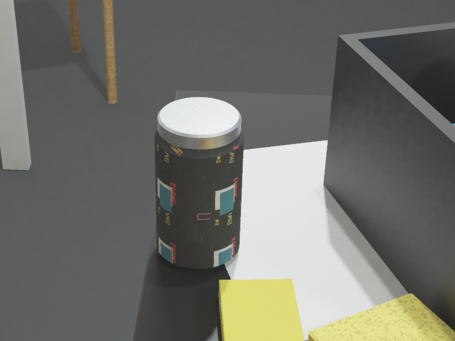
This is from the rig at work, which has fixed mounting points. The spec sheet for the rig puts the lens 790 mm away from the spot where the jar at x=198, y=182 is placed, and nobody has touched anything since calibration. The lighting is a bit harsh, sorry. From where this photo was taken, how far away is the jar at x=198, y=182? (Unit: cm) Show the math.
Distance ≈ 79.0 cm (given)
Answer: 79.0 cm
